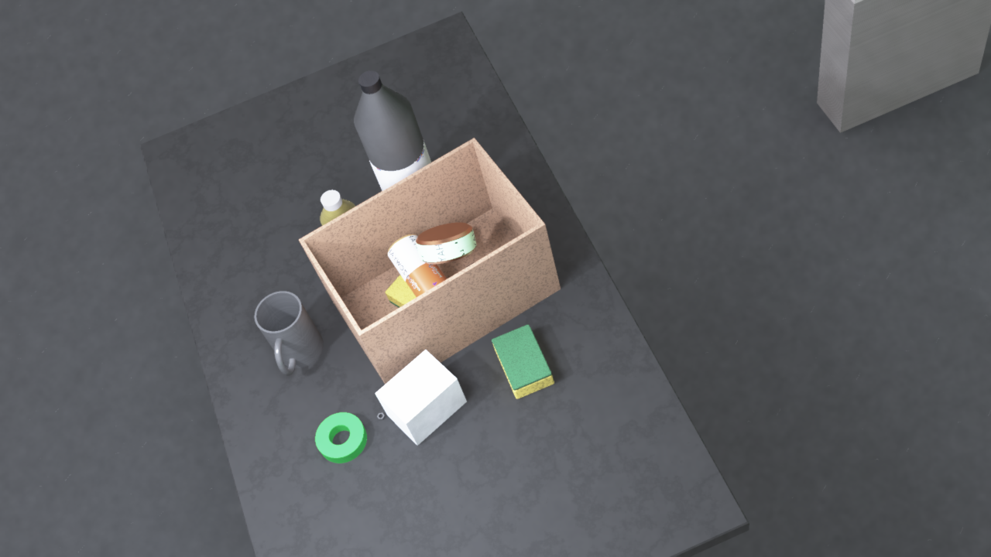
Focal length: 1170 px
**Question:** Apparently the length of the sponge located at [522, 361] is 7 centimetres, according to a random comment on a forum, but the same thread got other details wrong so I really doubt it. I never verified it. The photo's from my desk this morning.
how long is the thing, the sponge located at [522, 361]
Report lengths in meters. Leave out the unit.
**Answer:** 0.1

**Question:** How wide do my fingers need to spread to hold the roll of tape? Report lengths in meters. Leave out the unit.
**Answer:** 0.07

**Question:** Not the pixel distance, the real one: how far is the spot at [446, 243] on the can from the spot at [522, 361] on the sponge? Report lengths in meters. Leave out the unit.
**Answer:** 0.2

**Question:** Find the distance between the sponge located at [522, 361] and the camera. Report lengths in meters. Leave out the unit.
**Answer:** 1.67

